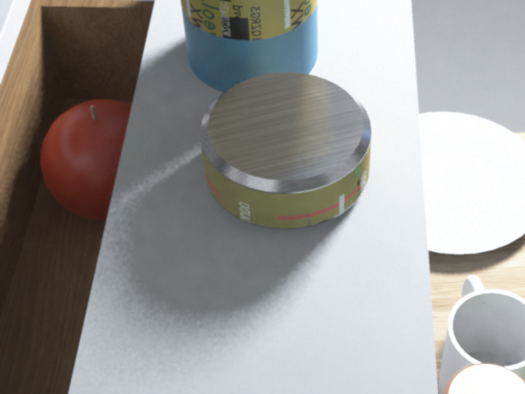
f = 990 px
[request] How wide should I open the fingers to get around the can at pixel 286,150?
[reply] 3.2 in.
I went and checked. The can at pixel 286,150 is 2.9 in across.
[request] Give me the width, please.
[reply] 2.9 in.
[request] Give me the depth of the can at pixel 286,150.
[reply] 16.9 in.
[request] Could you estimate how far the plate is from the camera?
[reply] 35.3 in.
